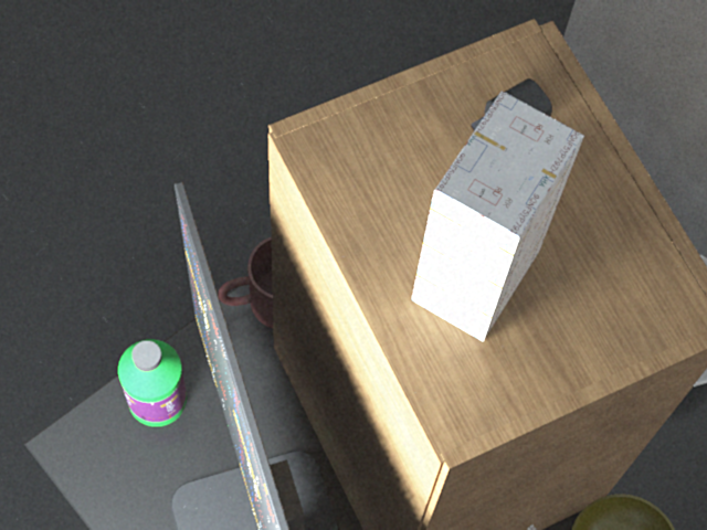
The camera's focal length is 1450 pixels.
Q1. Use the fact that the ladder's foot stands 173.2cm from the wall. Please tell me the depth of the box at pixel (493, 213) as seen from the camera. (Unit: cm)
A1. 96.4cm

